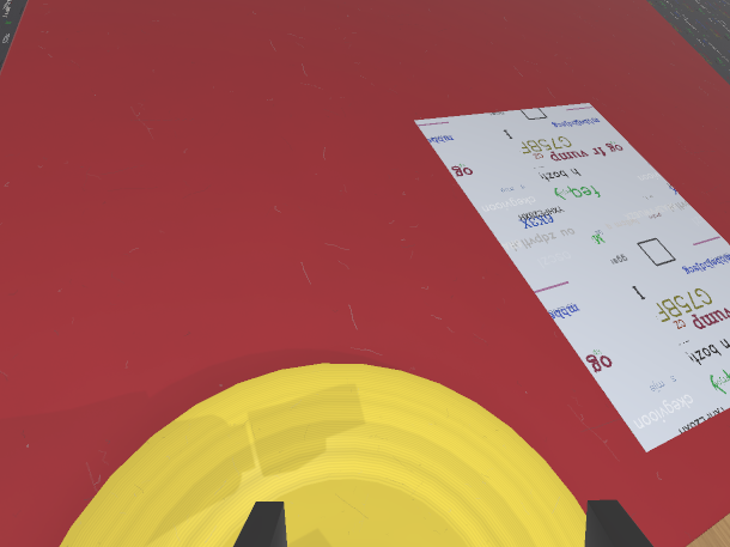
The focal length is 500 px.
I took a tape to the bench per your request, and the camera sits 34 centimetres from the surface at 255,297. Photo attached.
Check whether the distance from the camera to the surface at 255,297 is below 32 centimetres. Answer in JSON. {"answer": false}
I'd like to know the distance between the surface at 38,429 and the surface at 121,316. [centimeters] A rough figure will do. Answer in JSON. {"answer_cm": 7}
